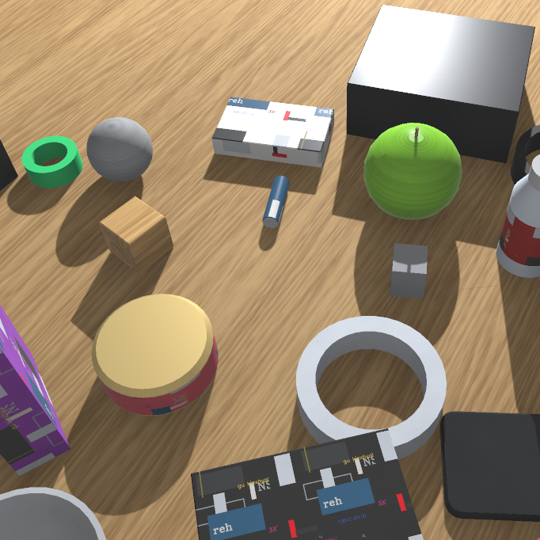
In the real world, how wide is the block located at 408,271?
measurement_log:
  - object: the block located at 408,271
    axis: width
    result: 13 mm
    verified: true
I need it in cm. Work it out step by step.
True size = 1.3 cm (from the question)
There's nothing to calculate: the width is 1.3 cm.
